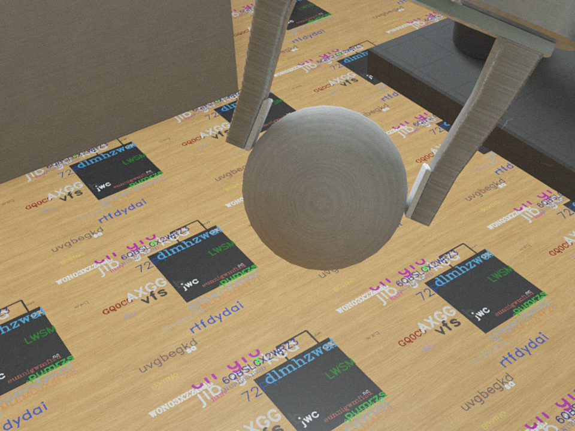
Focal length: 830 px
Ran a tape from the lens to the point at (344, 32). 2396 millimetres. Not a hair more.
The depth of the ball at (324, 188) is 302 millimetres.
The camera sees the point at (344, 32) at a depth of 2396 millimetres.
